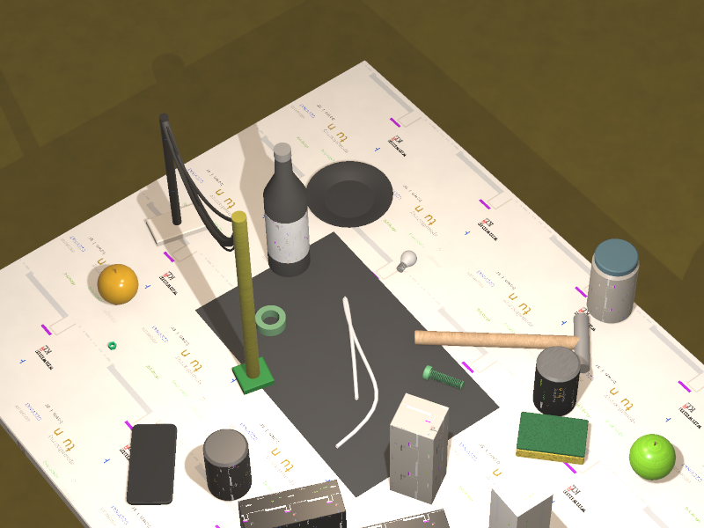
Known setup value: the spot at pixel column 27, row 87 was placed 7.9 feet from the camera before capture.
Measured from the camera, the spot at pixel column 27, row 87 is 7.9 feet away.
